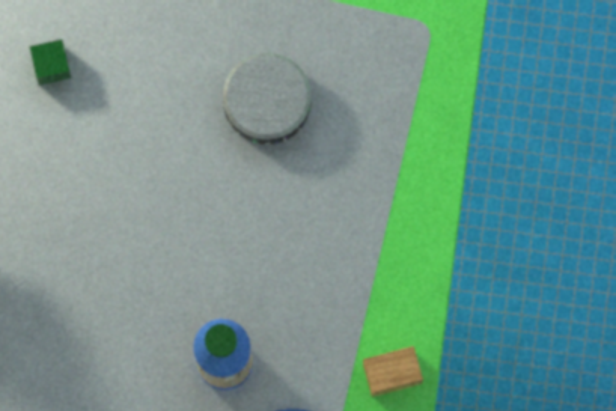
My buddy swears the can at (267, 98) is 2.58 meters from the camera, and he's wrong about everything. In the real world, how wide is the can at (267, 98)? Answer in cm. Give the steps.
Distance ≈ 321.7 cm
Edges: (223, 98), (311, 98)
Size in pixels = 311 − 223 = 88 px
Focal length ≈ 3350 px
True size = distance × size in pixels / focal length = 321.7 × 88 / 3350 = 8.5 cm
